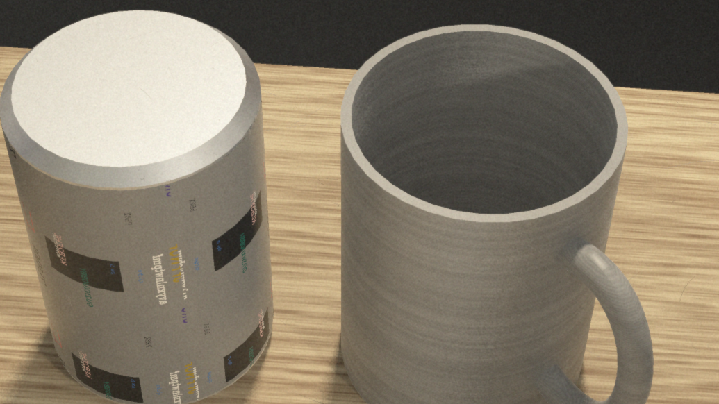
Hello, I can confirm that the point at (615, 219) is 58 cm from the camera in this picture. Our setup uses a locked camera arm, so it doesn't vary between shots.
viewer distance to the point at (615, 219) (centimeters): 58
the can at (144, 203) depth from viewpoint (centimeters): 43.3
